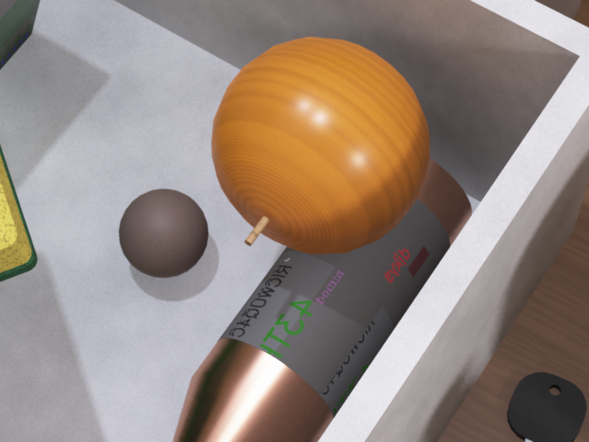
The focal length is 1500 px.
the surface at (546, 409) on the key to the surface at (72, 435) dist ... 164 mm
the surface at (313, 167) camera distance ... 443 mm
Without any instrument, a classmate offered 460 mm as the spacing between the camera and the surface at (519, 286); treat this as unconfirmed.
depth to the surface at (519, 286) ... 502 mm
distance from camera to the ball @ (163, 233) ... 519 mm
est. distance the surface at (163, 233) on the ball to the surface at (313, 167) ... 94 mm
